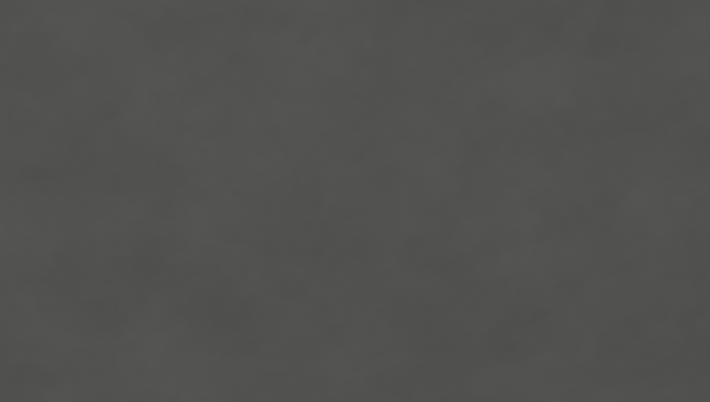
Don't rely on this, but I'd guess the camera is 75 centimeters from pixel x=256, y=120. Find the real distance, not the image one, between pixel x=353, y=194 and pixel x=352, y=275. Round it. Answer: About 6 centimeters
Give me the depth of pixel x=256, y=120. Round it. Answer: About 101 centimeters
